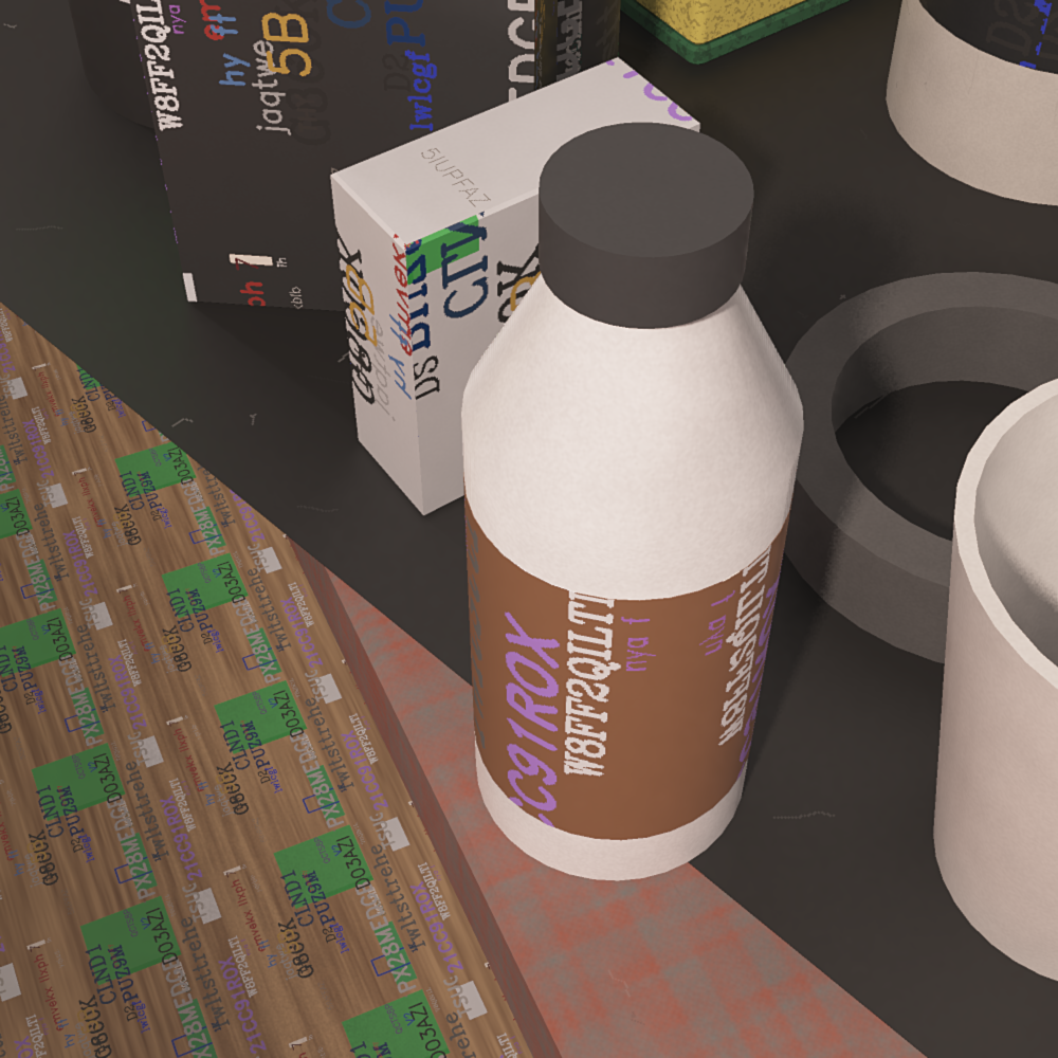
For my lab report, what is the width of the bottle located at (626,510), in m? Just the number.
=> 0.052
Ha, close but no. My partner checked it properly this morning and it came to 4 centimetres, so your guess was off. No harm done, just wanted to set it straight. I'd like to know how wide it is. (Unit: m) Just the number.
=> 0.04
